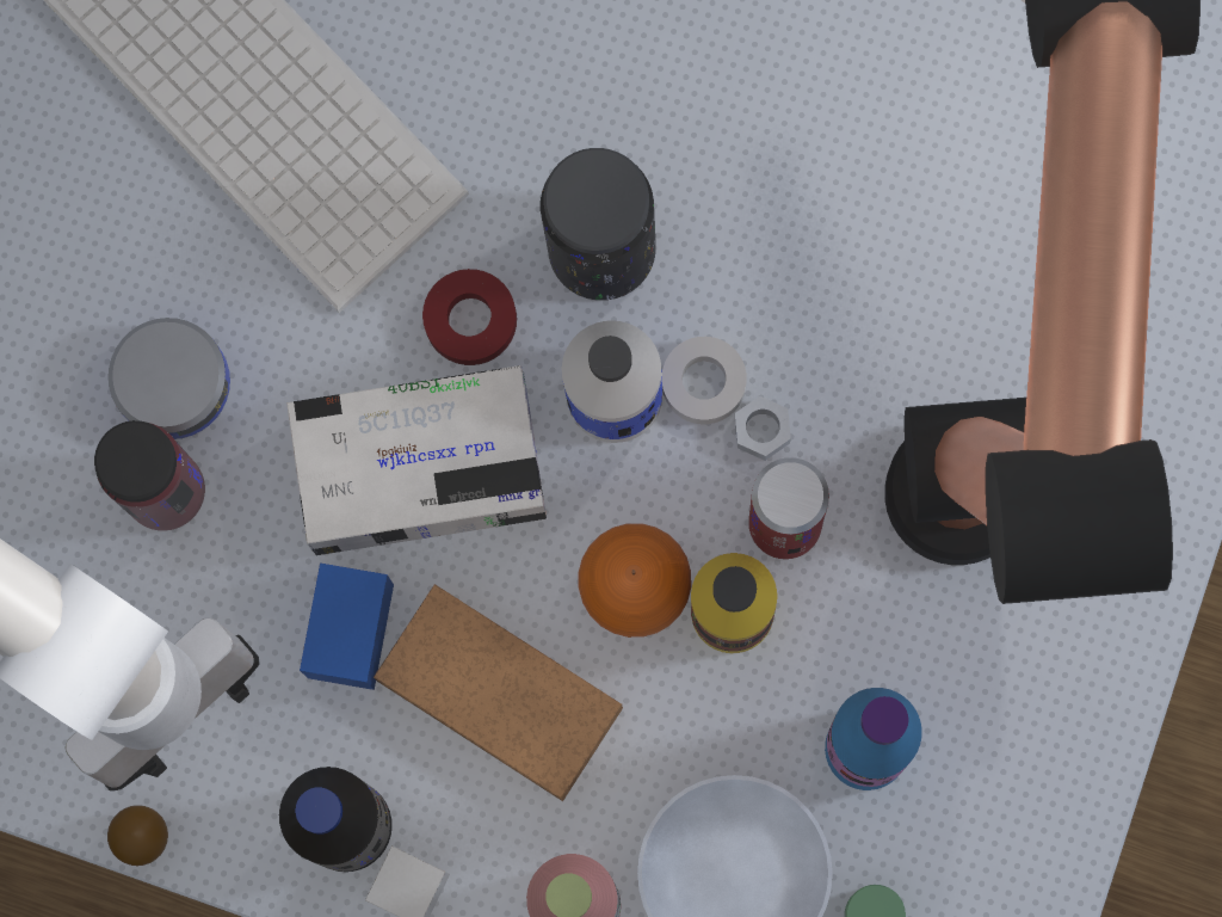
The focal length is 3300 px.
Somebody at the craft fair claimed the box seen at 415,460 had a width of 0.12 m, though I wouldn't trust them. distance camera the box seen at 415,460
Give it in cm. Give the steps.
Real size ≈ 11.0 cm
Edges: (403, 385), (428, 537)
Size in pixels = √((428 − 403)² + (537 − 385)²) = 154 px
Depth = focal length × real size ÷ size in pixels = 3300 × 11.0 ÷ 154 = 235.7 cm
